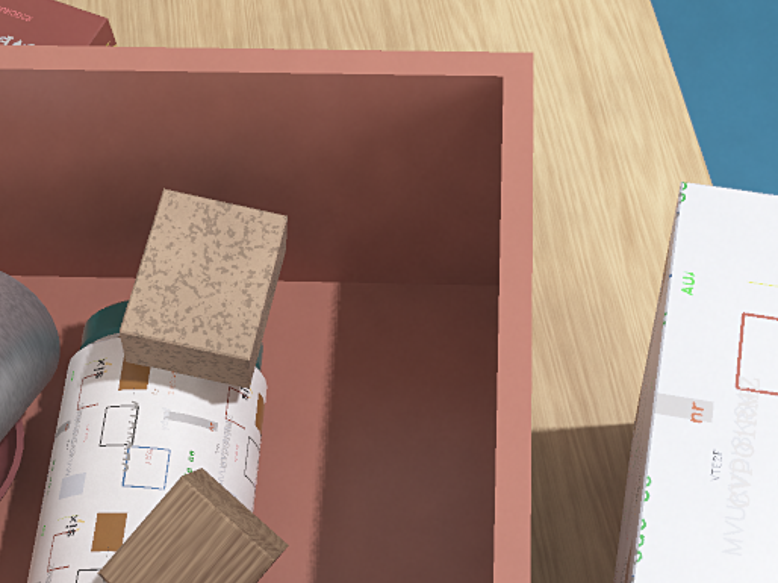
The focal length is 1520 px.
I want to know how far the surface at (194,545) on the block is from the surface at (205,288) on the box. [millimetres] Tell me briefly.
Close to 105 millimeters.
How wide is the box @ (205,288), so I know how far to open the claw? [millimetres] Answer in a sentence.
I'd put it at 52 millimeters.
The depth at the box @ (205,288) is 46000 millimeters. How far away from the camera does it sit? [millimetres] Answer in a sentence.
About 584 millimeters, going by the photo. Is 46000 millimeters a typo?
